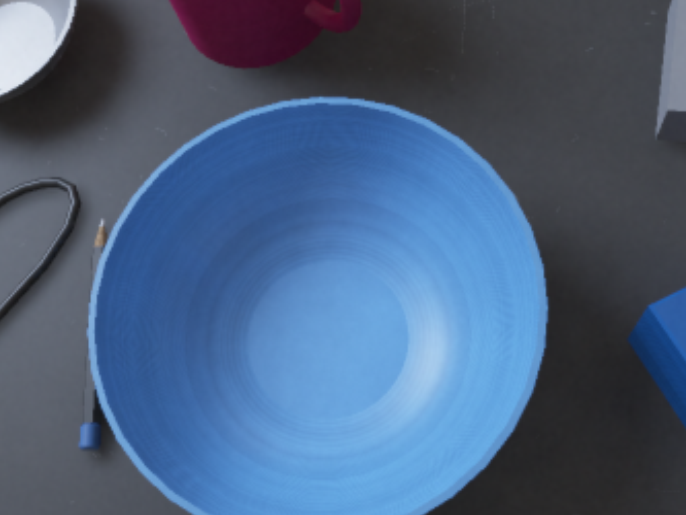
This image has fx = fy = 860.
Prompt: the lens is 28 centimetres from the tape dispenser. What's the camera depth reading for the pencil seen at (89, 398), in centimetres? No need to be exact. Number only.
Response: 42

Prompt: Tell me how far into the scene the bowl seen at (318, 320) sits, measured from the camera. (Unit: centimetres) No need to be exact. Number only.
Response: 42

